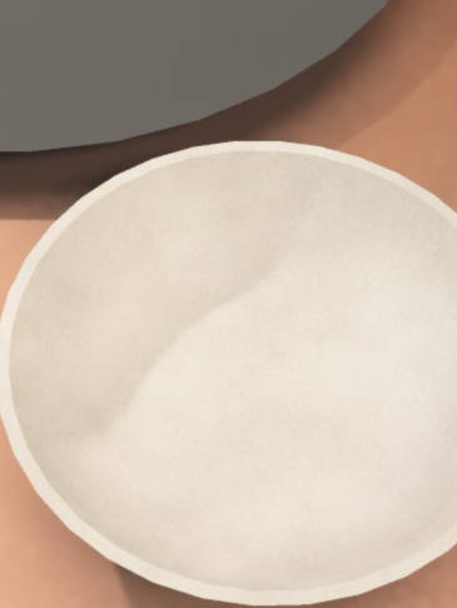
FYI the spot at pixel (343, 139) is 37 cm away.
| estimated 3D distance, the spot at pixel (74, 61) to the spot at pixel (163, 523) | 14 cm |
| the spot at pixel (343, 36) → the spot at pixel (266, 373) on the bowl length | 10 cm |
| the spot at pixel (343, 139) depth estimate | 37 cm |
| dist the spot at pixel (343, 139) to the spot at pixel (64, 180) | 8 cm |
